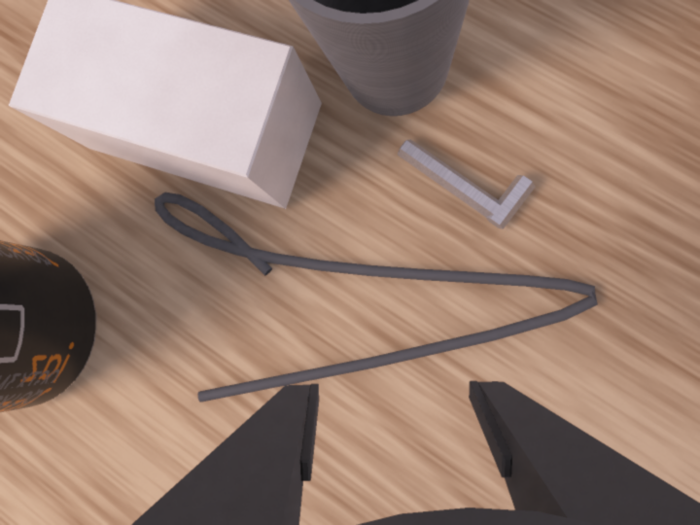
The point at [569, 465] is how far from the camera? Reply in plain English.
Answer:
The camera depth at the point at [569, 465] is 10.6 centimeters.
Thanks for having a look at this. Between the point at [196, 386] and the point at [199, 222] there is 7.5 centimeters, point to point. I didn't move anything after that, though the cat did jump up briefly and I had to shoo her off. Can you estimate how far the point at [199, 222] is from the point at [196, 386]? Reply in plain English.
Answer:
The distance from the point at [196, 386] to the point at [199, 222] is 7.5 centimeters.
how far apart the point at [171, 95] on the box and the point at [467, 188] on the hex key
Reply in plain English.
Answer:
The Euclidean distance from the point at [171, 95] on the box to the point at [467, 188] on the hex key measures 12.5 centimeters.
